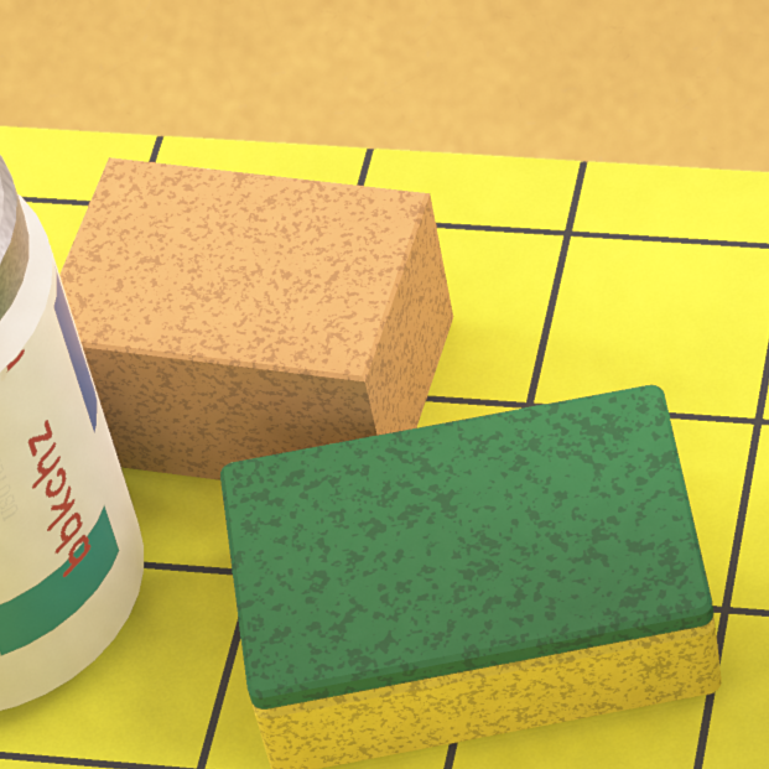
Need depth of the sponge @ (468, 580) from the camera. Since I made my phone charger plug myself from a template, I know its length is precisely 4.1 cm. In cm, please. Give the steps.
Real span ≈ 9.2 cm
Edge pixels: (239, 622), (696, 535)
Apparent span = √((696 - 239)² + (622 - 535)²) = 465 px
Focal length ≈ 3610 px
Distance from the camera = focal length × real span / apparent span = 3610 × 9.2 / 465 = 71.4 cm
